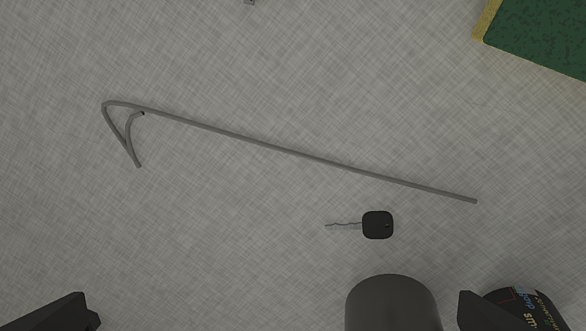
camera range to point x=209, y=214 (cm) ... 36.8
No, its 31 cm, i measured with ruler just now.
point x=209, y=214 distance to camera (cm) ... 31
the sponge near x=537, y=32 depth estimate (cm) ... 20.5
